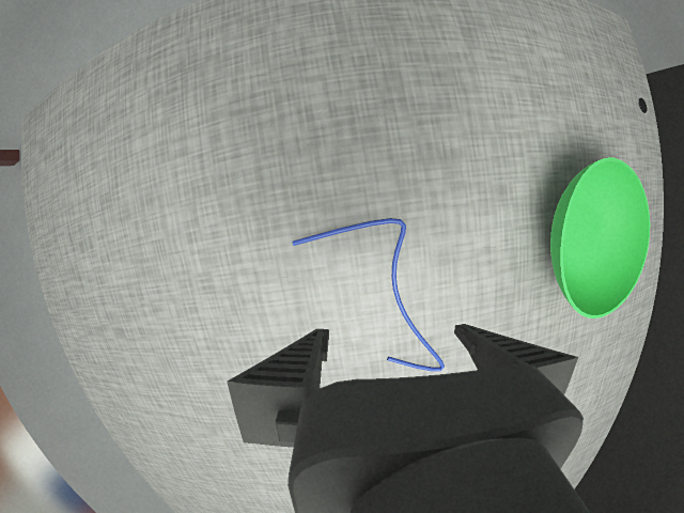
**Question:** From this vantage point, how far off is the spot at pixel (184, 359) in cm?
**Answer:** 25.5 cm

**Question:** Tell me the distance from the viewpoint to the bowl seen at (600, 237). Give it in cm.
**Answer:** 21.4 cm

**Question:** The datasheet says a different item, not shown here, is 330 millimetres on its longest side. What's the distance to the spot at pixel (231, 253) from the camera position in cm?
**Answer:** 22.9 cm

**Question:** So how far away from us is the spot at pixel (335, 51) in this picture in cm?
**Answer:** 19 cm

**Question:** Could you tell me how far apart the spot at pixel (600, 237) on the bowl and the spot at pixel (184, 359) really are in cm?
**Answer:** 45.4 cm

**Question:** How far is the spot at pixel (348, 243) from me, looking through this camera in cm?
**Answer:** 22.5 cm

